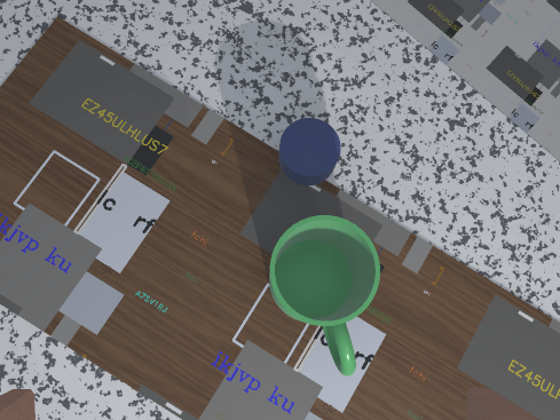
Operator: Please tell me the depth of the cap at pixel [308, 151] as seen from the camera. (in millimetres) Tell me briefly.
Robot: Maybe 386mm.
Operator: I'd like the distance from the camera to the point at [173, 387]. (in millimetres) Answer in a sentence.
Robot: The camera is 376mm from the point at [173, 387].
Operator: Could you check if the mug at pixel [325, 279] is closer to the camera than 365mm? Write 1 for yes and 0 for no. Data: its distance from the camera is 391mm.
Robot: 0
